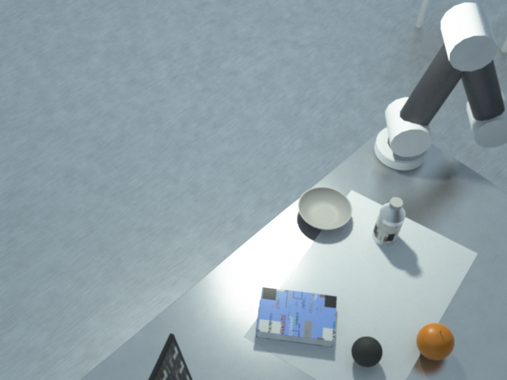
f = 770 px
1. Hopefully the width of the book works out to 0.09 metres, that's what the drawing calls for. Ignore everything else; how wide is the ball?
0.06 metres
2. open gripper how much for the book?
0.12 metres
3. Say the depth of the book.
1.73 metres
